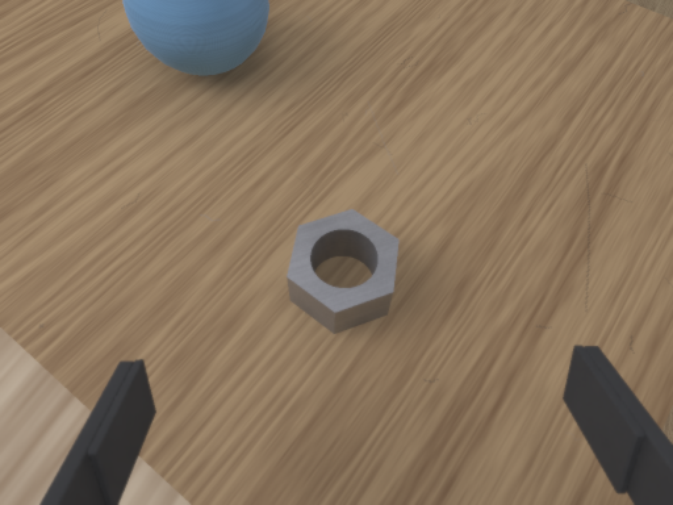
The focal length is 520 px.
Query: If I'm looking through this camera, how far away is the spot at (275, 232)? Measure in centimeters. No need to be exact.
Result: 22 cm
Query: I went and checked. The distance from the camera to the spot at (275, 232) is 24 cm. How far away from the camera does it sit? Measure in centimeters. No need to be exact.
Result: 24 cm
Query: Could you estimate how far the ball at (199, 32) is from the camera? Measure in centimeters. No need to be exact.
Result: 24 cm
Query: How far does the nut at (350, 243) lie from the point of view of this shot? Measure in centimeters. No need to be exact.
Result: 22 cm
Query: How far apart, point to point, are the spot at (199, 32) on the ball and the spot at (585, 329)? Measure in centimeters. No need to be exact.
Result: 22 cm
